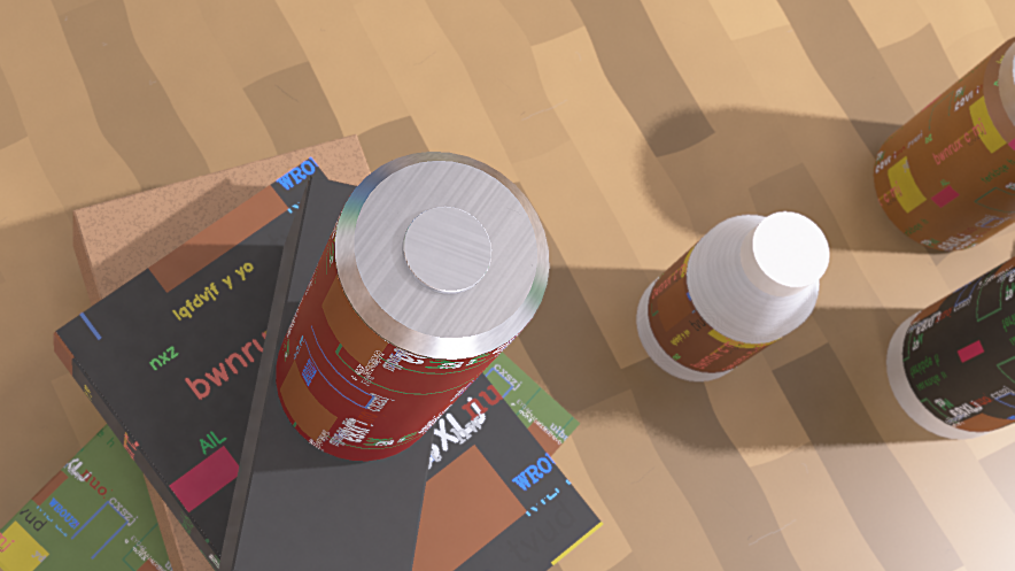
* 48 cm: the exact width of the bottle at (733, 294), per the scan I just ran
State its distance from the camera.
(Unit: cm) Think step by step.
48 cm can't be right, so I'll go by the picture.
True size ≈ 4.8 cm
Edges: (694, 245), (774, 340)
Size in pixels = sqrt((774 - 694)^2 + (340 - 245)^2) = 124 px
Focal length ≈ 1650 px
Depth = focal length * true size / size in pixels = 1650 * 4.8 / 124 = 63.9 cm
